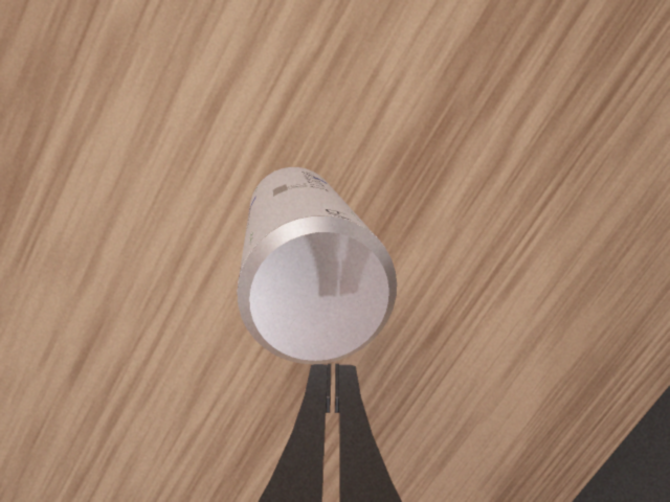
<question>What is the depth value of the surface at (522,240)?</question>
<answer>29.3 centimetres</answer>
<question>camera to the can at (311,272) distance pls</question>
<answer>13.2 centimetres</answer>
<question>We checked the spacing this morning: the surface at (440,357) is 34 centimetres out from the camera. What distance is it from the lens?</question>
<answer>34 centimetres</answer>
